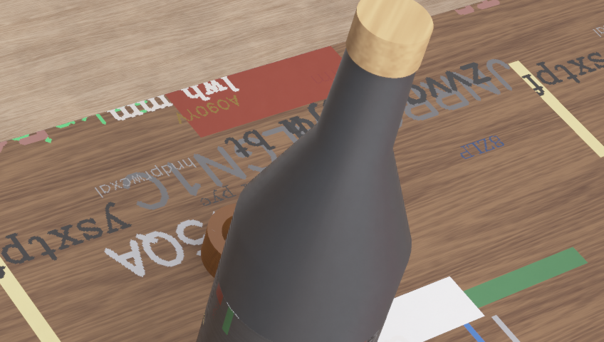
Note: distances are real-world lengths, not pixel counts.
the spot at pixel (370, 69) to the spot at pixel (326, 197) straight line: 0.063 metres.
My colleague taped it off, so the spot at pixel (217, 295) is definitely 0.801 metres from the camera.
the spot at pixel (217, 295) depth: 0.801 metres.
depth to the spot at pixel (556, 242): 1.09 metres.
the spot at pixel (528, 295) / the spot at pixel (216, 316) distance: 0.299 metres.
